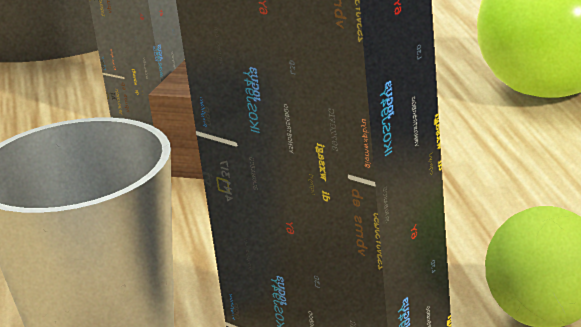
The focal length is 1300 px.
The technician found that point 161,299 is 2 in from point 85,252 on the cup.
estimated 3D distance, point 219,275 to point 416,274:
4 in.
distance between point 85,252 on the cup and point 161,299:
2 in.
